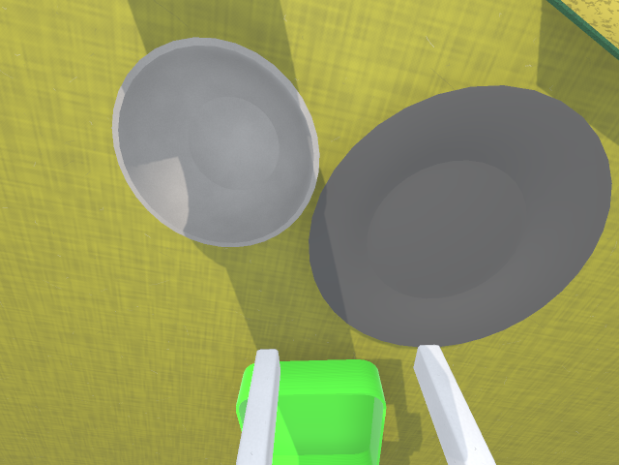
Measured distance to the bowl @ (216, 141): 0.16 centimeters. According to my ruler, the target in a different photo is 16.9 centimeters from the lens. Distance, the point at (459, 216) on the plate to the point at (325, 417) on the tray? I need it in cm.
about 25.9 centimeters
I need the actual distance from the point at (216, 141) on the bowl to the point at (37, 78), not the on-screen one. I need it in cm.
about 10.7 centimeters
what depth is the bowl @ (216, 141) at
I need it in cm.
0.16 centimeters can't be right. It looks like about 18 centimeters.
